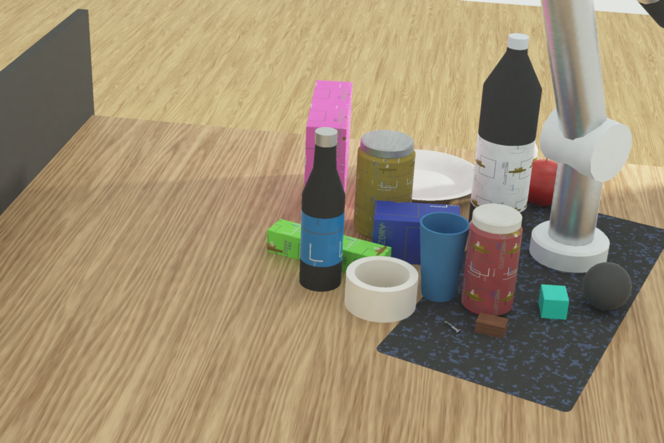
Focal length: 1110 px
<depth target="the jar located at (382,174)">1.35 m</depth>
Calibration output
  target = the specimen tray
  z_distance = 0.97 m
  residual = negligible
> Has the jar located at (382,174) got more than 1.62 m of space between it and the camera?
no
